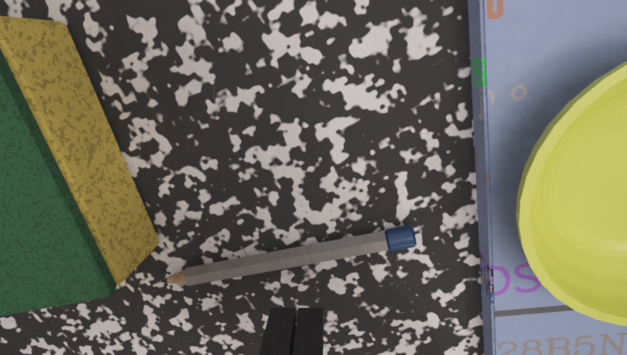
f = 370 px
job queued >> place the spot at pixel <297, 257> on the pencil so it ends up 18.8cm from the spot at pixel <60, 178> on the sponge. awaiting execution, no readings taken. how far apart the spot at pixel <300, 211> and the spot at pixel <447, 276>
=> 7cm
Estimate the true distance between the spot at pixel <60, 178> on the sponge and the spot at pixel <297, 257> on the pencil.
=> 8.9cm
